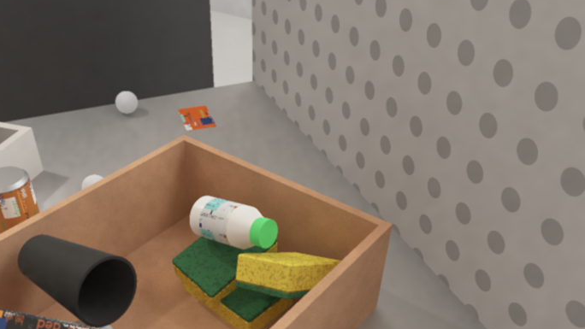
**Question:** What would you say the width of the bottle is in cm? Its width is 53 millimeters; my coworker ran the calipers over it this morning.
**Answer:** 5.3

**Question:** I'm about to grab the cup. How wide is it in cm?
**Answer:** 7.3

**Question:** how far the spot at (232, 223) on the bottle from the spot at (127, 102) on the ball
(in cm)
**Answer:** 64.8

